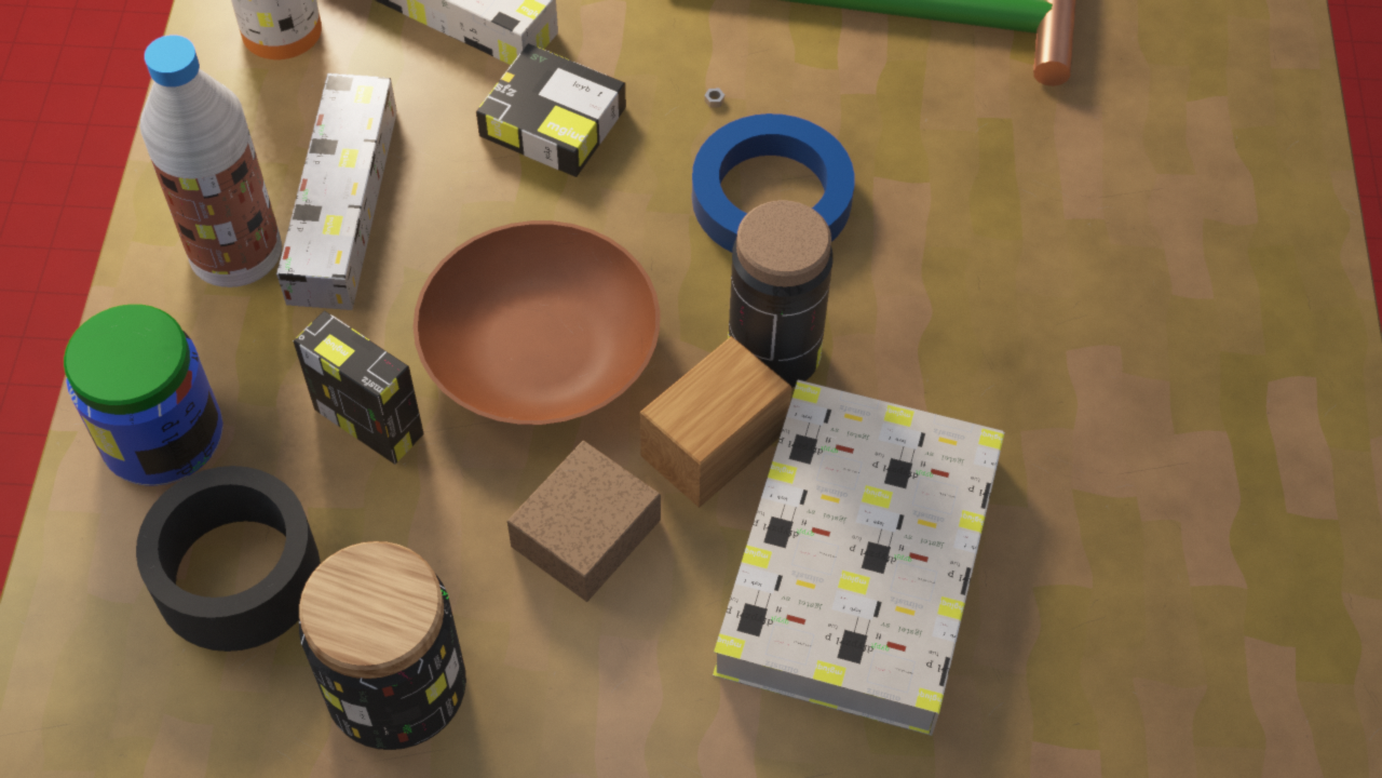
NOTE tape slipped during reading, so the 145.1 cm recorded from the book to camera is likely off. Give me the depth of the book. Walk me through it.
Physical size ≈ 20.0 cm
Edge pixels: (820, 705), (895, 404)
Size in the image = √((895 - 820)² + (705 - 404)²) = 310 px
Focal length ≈ 1850 px
Depth = focal length × physical size / size in the image = 1850 × 20.0 / 310 = 119.4 cm
